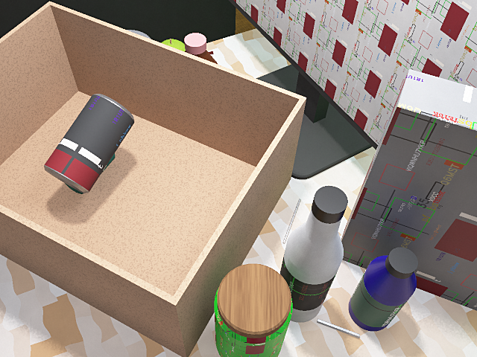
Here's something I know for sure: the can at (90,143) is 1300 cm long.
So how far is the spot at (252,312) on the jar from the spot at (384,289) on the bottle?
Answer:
15 cm
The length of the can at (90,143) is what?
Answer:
That 1300 cm doesn't fit this picture. I'd estimate 12.3 cm.
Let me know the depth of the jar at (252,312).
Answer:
46.7 cm
